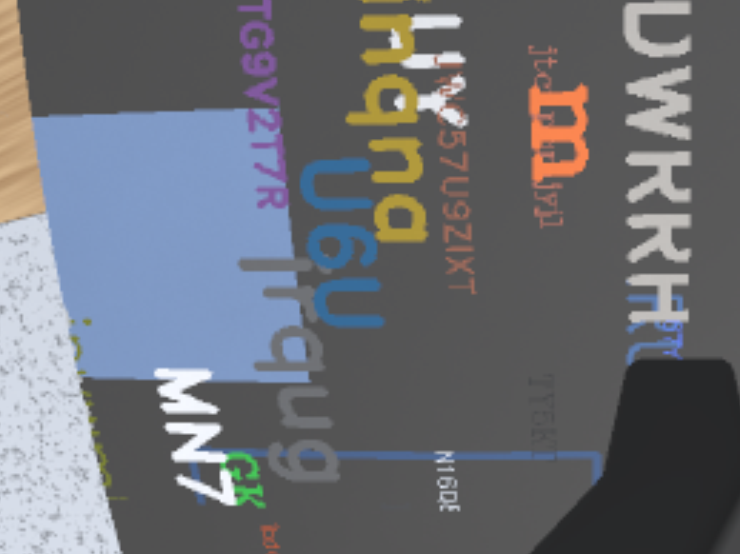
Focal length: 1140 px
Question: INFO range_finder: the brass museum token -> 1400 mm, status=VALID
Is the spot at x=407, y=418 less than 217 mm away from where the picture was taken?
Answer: Yes

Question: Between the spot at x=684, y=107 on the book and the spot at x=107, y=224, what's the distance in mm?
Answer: 93 mm

